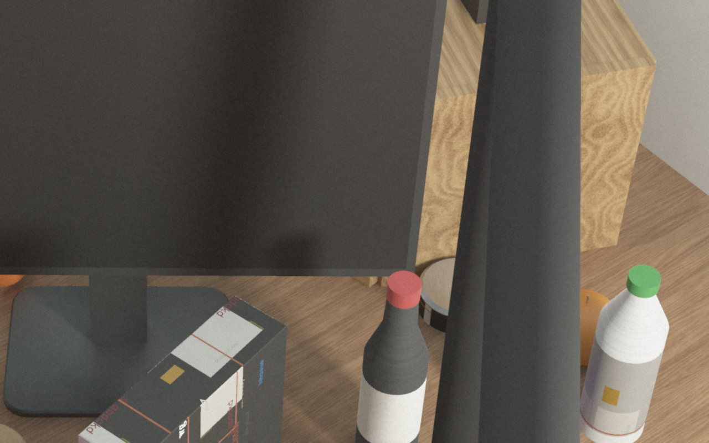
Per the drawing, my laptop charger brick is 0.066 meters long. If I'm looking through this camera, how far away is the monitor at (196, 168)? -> 1.77 meters.
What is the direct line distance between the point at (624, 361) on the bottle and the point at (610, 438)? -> 0.11 meters.
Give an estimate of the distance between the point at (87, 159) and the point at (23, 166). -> 0.06 meters.
